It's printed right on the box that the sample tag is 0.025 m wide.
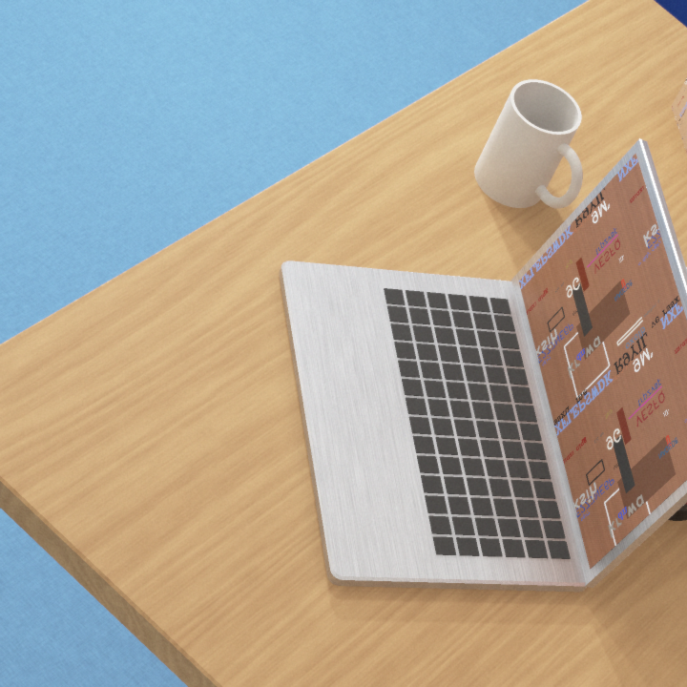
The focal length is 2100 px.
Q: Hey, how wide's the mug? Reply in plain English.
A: The span of the mug from edge to edge is 0.09 m.
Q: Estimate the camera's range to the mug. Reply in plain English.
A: The z-distance from the camera to the mug is 1.83 m.
